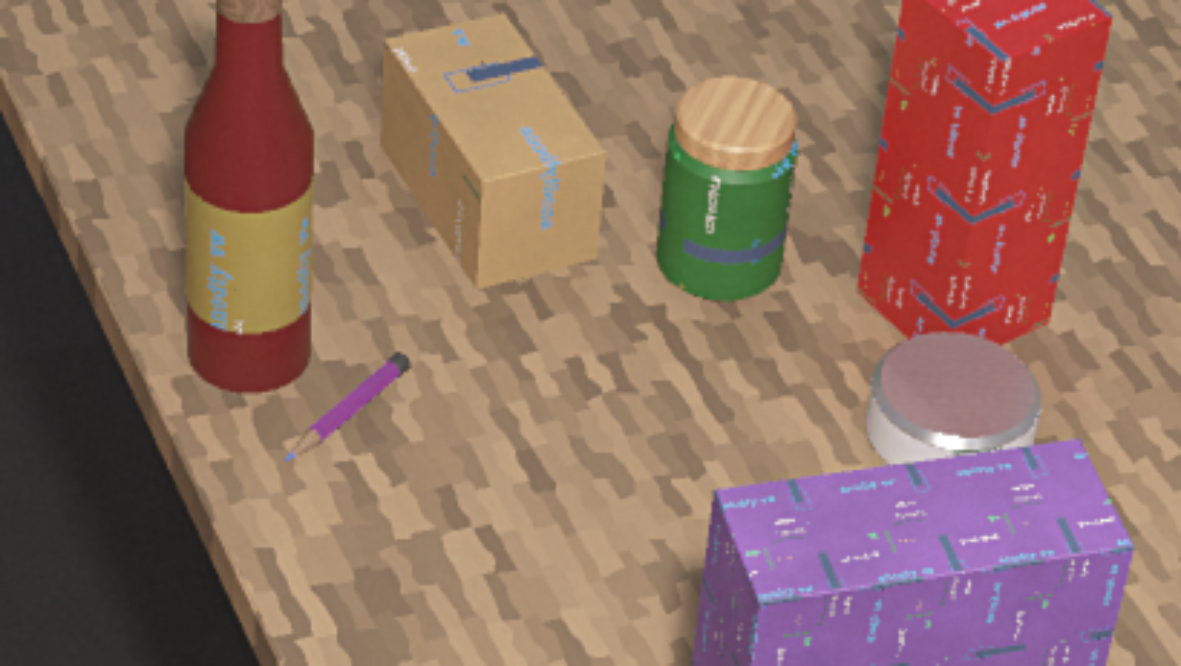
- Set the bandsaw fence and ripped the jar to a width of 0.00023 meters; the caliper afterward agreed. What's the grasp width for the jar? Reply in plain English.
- Roughly 0.07 meters. The 0.00023 meters figure must have the wrong number or unit.
